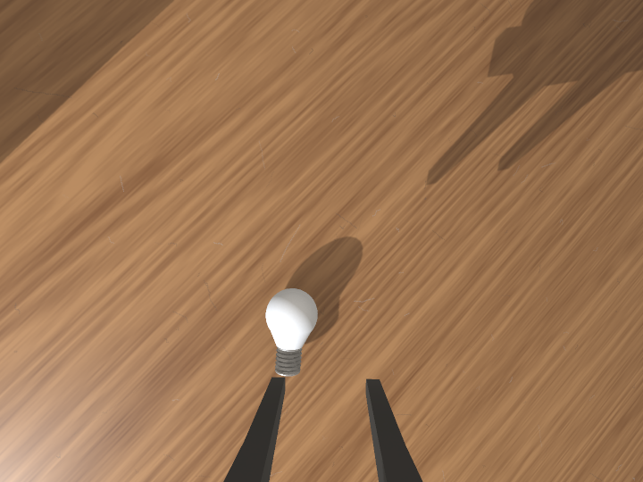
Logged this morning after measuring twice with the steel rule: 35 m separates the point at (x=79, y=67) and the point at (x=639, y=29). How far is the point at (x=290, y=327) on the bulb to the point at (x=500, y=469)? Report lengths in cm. The distance is about 18.2 centimeters.
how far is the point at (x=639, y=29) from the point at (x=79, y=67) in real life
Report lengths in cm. Roughly 35.3 centimeters. The 35 m figure must have the wrong number or unit.
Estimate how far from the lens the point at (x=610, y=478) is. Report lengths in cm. Close to 23.6 centimeters.
